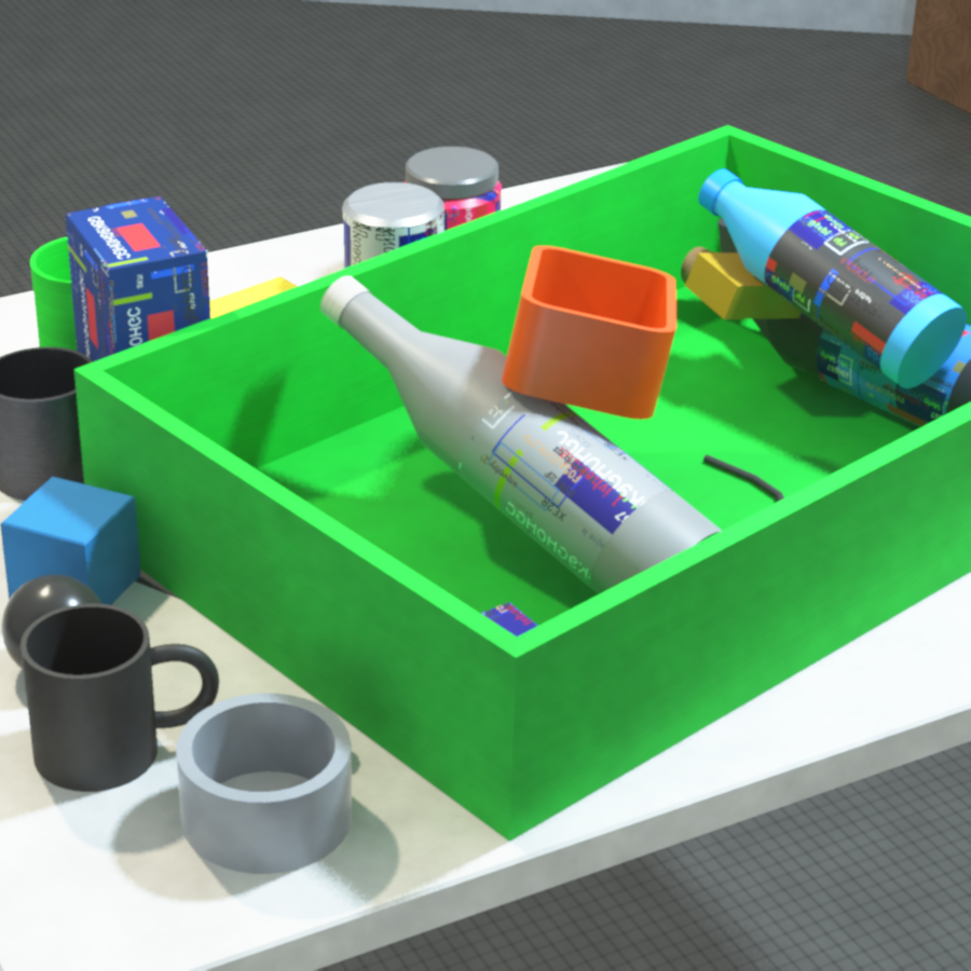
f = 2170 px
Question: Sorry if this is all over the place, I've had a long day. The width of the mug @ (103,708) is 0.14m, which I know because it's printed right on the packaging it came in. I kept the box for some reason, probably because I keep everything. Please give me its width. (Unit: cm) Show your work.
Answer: Actual size ~ 14.0 cm, as given
Answer: 14.0 cm
